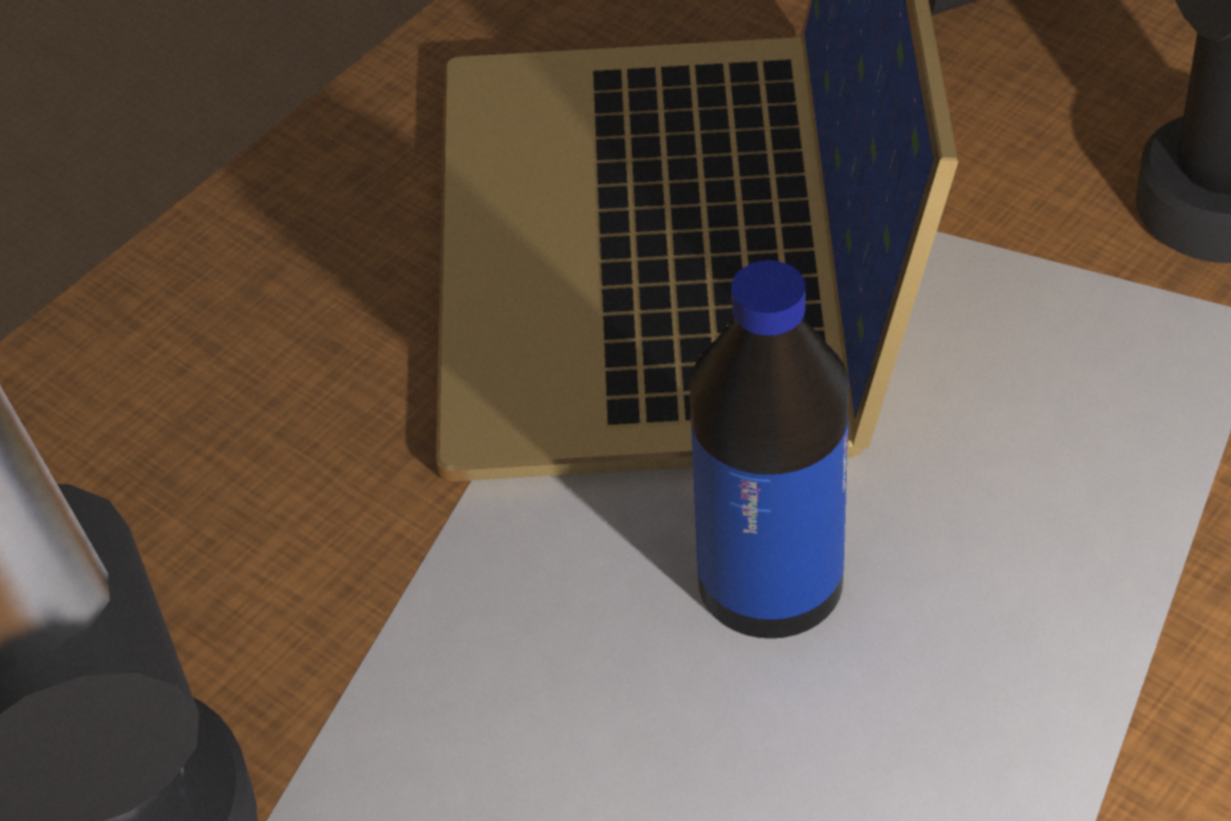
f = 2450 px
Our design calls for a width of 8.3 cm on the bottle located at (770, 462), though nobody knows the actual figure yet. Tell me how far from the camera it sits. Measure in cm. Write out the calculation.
True size: about 6.6 cm
Opposite edges: (692, 449), (847, 449)
Apparent size = 847 - 692 = 155 px
Distance = focal length * true size / apparent size = 2450 * 6.6 / 155 = 104.3 cm
